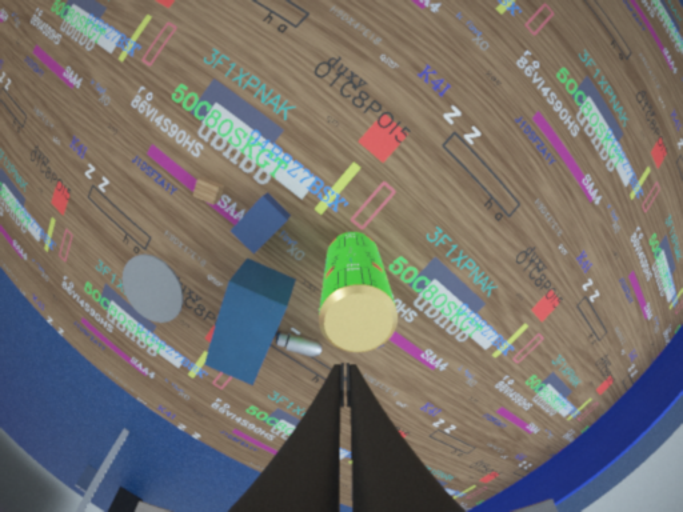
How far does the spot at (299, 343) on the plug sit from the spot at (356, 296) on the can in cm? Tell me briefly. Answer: roughly 17.5 centimetres
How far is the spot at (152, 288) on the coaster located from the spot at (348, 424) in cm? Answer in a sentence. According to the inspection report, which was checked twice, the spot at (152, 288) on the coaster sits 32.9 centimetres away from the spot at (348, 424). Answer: No need to estimate: it's 32.9 centimetres.
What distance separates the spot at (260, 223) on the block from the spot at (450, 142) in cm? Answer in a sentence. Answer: I get 20.3 centimetres.
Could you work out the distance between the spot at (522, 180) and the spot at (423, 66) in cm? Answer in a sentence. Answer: I get 16 centimetres.
